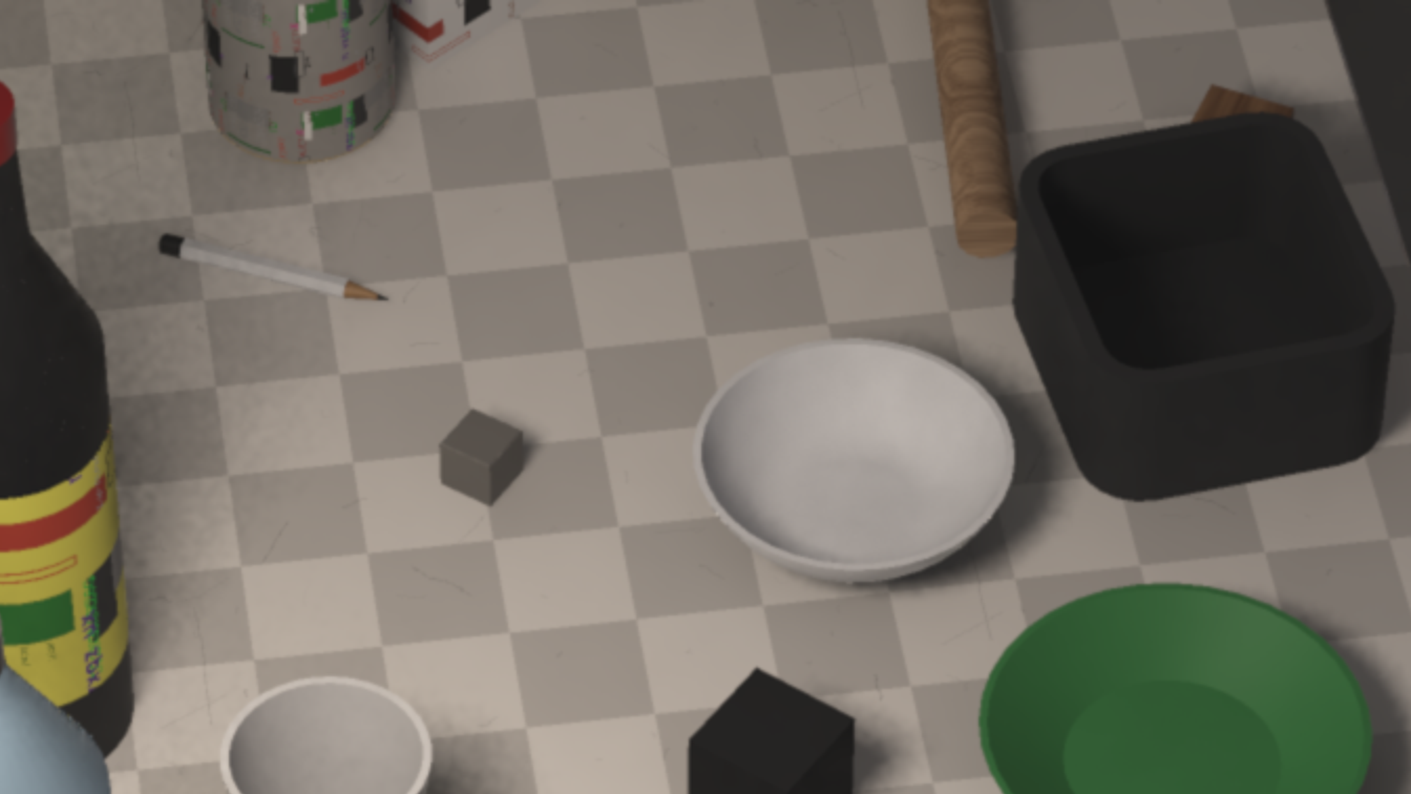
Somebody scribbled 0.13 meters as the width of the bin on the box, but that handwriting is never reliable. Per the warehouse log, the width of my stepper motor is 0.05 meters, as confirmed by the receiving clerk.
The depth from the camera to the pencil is 2.63 meters.
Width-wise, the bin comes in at 0.14 meters.
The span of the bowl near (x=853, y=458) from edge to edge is 0.12 meters.
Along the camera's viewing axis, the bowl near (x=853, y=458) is 2.56 meters out.
